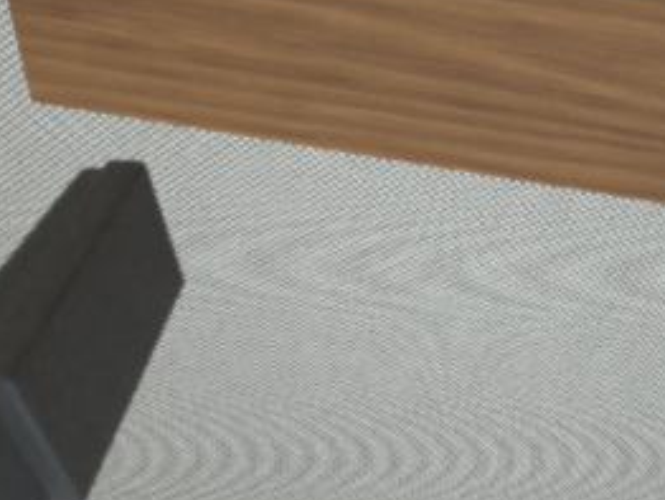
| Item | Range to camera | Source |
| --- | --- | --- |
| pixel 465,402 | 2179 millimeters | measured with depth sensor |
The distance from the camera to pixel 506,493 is 2495 millimeters.
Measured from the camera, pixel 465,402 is 2179 millimeters away.
